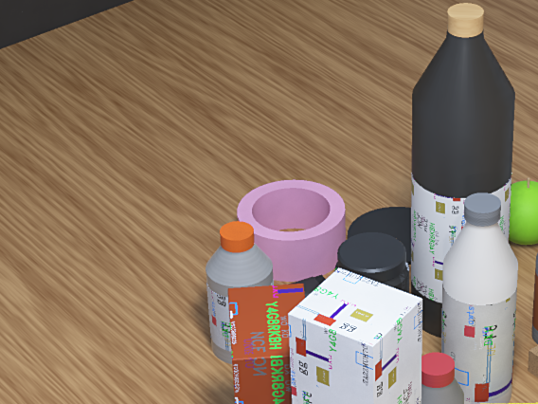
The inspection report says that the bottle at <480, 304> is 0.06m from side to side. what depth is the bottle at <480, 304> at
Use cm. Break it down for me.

Real size ≈ 6.0 cm (from the question)
Edge pixels: (442, 302), (515, 305)
Size in pixels = √((515 − 442)² + (305 − 302)²) = 73 px
Focal length ≈ 1860 px
Depth = focal length × real size / size in pixels = 1860 × 6.0 / 73 = 152.9 cm
